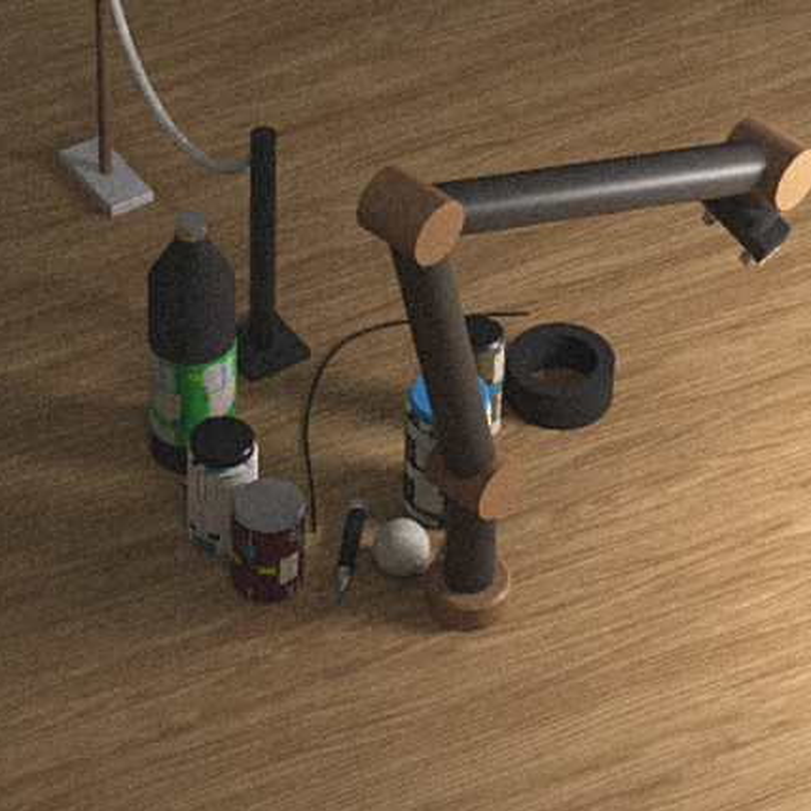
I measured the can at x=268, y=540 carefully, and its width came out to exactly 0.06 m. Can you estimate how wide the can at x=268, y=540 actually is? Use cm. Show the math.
Physical size = 6.0 cm (as stated)
Answer: 6.0 cm
